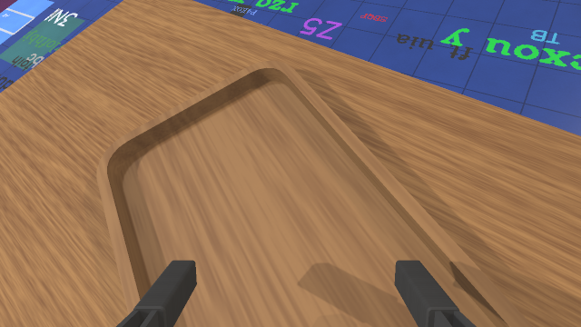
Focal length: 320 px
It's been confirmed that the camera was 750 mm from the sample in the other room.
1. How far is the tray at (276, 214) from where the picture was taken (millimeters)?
Approx. 171 mm.
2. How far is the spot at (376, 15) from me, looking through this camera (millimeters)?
Approx. 244 mm.
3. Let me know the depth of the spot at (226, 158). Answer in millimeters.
Approx. 197 mm.
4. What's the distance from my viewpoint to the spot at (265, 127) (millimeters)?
Approx. 204 mm.
